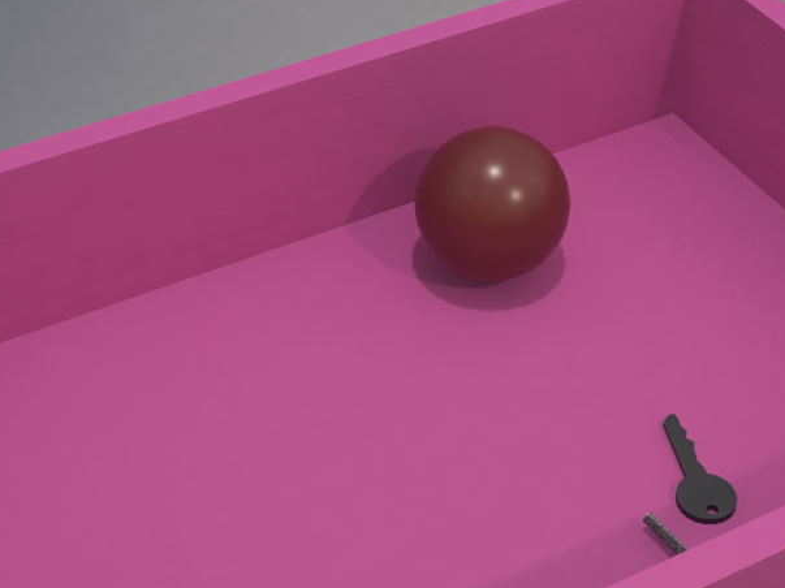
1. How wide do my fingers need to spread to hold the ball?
5.5 centimetres
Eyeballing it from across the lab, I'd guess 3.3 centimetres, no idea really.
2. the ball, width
5.5 centimetres
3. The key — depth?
51.7 centimetres
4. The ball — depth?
55.5 centimetres
